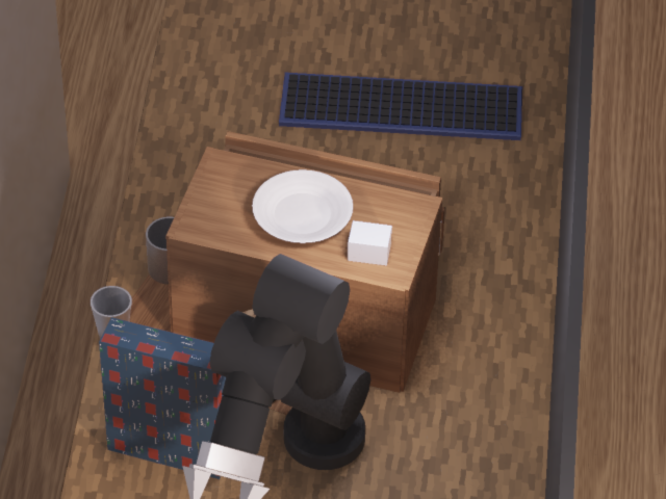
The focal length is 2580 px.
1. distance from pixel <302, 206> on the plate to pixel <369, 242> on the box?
Roughly 0.16 m
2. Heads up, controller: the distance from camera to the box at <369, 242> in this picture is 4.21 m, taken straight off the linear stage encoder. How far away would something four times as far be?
16.84 m
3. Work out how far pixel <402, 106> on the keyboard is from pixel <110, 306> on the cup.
Roughly 0.74 m
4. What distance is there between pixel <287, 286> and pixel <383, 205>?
Roughly 0.47 m
